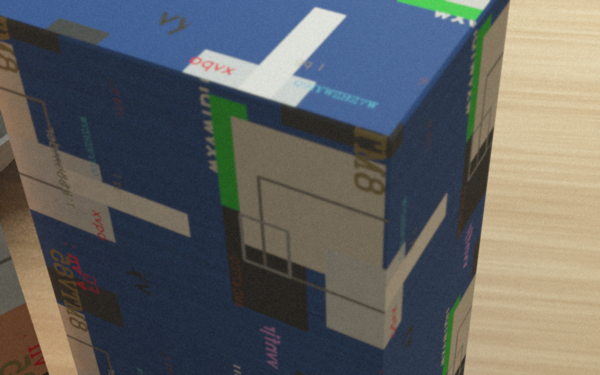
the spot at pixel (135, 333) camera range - 283 millimetres.
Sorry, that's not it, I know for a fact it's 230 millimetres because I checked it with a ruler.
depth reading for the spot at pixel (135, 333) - 230 millimetres.
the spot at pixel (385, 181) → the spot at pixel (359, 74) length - 19 millimetres.
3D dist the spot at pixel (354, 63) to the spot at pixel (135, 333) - 94 millimetres.
